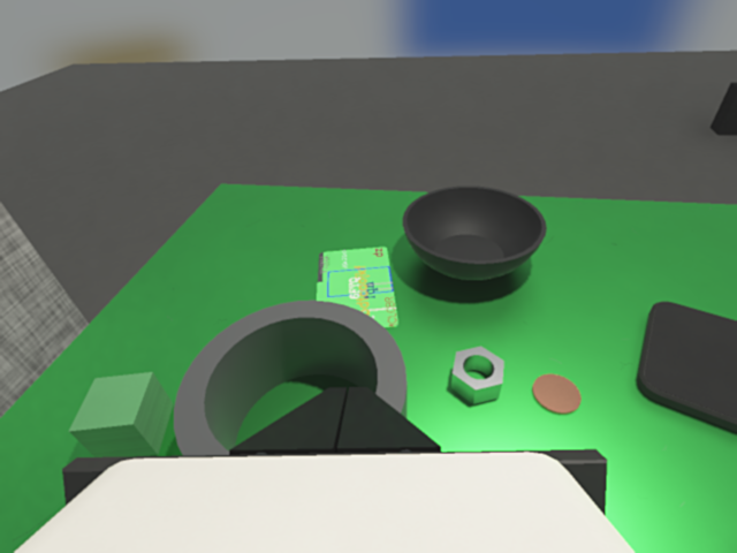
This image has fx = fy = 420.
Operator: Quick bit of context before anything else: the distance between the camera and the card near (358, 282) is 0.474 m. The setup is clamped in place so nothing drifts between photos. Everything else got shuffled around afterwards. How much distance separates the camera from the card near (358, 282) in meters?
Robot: 0.474 m
